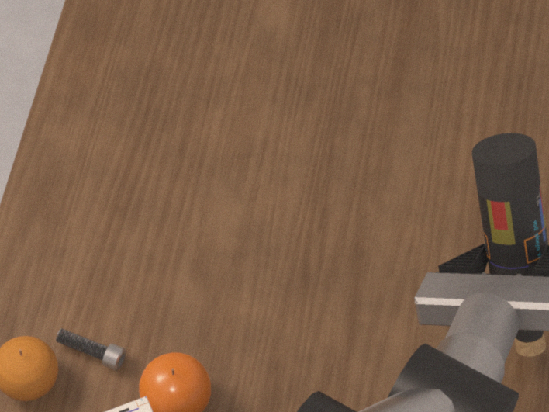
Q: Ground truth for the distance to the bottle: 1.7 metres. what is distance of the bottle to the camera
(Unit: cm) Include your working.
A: Distance from the camera = 170.0 cm, as given
Answer: 170.0 cm
